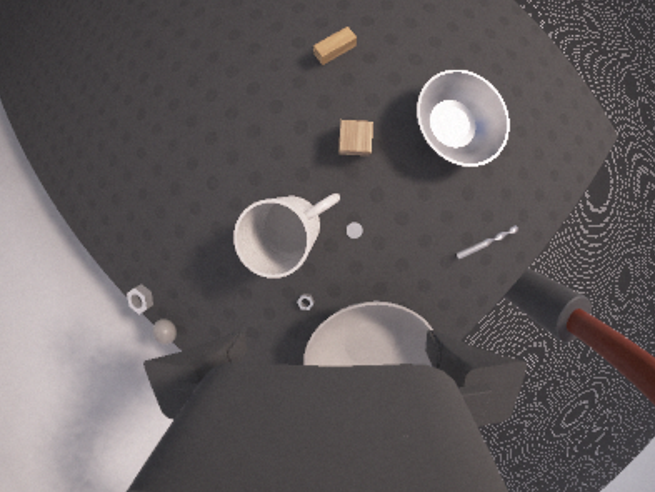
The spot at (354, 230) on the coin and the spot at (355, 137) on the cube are 12 centimeters apart.
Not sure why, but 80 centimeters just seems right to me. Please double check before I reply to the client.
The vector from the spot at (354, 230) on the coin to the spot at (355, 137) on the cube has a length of 12 centimeters.
